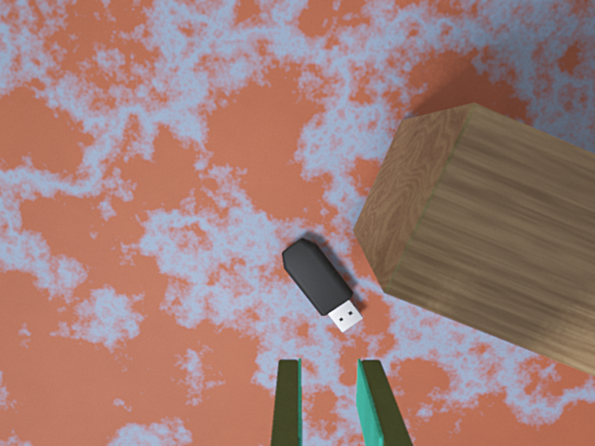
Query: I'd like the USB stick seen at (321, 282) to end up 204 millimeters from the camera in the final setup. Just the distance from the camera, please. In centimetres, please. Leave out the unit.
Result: 17.9
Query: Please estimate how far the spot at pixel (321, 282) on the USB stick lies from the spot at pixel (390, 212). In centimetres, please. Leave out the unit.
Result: 6.1
